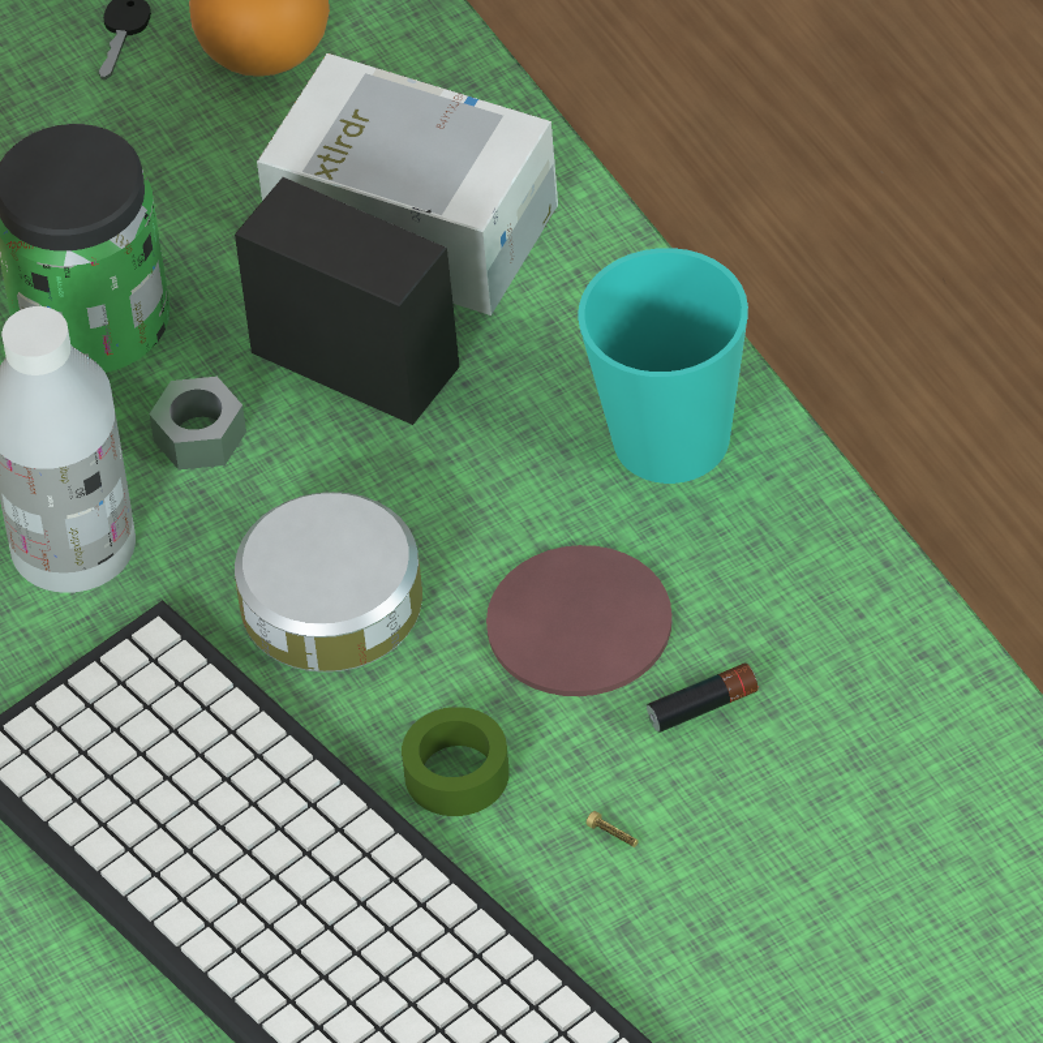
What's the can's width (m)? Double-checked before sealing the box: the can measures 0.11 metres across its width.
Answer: 0.11 metres
